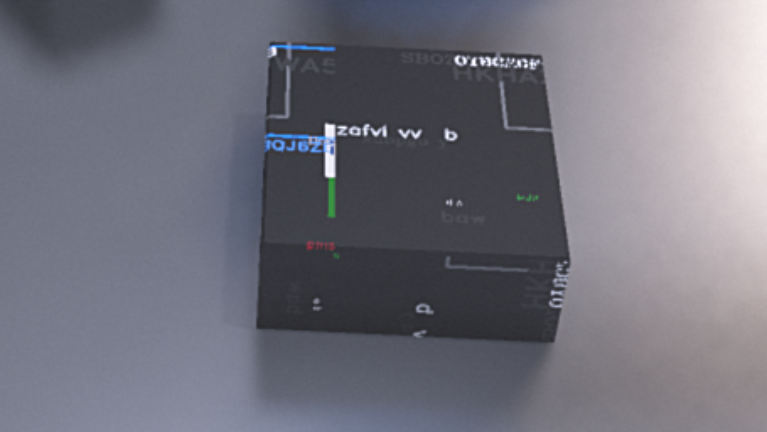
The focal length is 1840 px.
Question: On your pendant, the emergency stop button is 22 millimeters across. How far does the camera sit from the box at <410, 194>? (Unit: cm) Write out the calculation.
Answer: Physical size ≈ 7.1 cm
Edges: (264, 185), (560, 199)
Size in pixels = √((560 − 264)² + (199 − 185)²) = 296 px
Depth = focal length × physical size / size in pixels = 1840 × 7.1 / 296 = 44.1 cm
